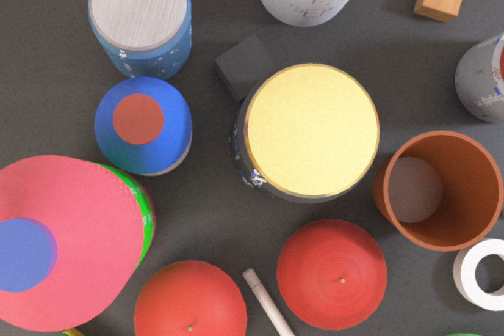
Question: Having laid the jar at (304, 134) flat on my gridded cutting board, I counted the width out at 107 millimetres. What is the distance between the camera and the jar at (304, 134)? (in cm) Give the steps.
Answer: Physical size ≈ 10.7 cm (as stated)
Endpoints: (235, 115), (376, 150)
Size in the image = √((376 − 235)² + (150 − 115)²) = 145 px
Focal length ≈ 840 px
Distance = focal length × physical size / size in the image = 840 × 10.7 / 145 = 62.0 cm
